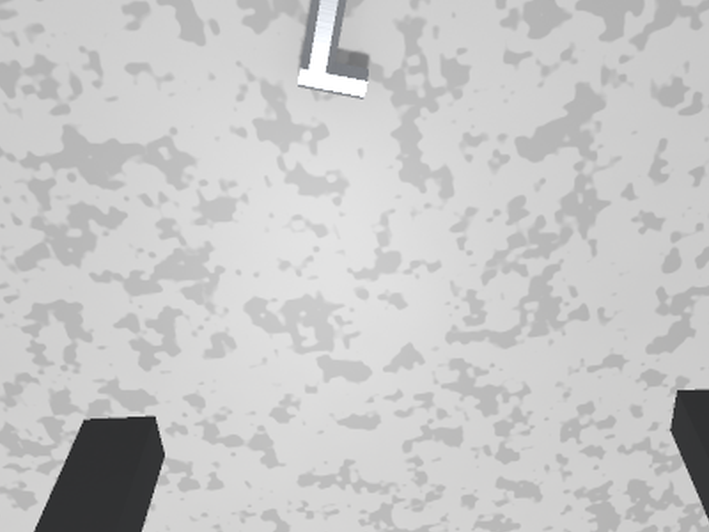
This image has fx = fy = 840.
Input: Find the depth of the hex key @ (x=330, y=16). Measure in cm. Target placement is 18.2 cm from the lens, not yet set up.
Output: It's about 22.2 centimetres away.
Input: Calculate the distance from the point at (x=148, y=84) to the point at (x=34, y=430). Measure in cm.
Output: It's about 14.2 centimetres.
